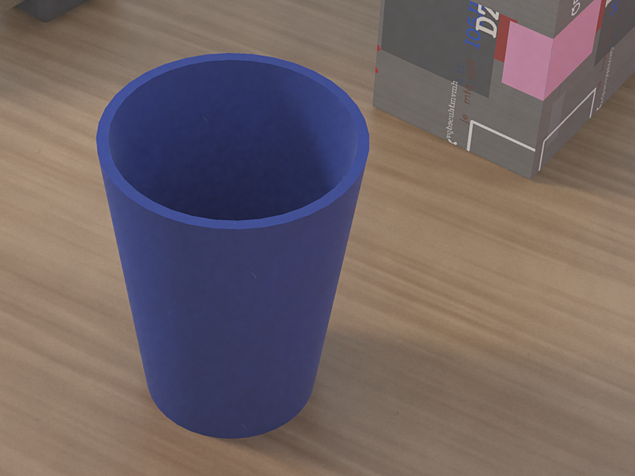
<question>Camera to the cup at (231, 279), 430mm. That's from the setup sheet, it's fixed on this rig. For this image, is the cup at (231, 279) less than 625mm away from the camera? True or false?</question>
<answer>True</answer>
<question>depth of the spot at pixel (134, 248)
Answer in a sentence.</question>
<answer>The depth is 437mm.</answer>
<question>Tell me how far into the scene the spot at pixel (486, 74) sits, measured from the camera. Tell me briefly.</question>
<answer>Depth: 550mm.</answer>
